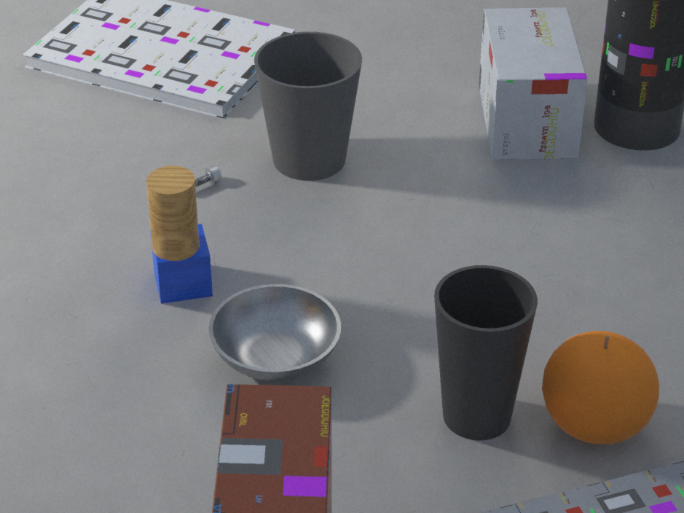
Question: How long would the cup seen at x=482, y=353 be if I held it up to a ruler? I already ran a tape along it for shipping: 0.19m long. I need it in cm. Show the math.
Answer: Physical size = 19.0 cm, as given
Answer: 19.0 cm
